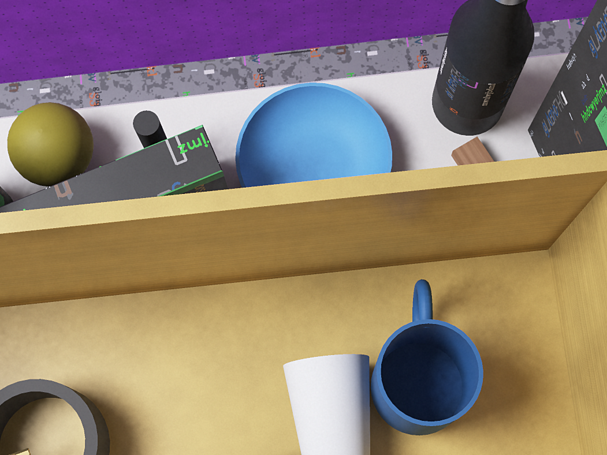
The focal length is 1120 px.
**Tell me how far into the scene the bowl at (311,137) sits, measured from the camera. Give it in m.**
0.916

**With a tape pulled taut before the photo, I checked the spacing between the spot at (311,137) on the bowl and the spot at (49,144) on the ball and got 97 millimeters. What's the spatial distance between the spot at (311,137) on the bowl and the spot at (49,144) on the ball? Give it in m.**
0.097

